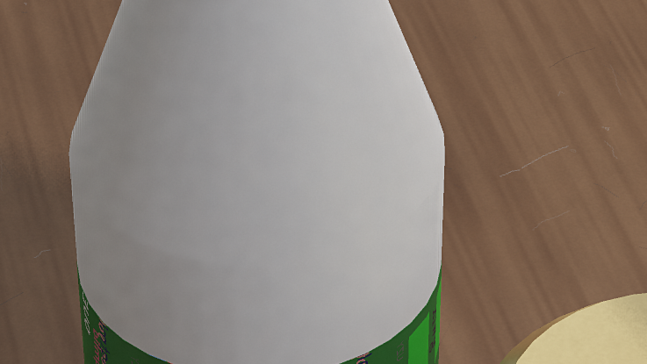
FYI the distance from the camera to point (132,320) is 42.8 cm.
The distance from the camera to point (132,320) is 42.8 cm.
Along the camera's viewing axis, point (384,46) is 41.4 cm out.
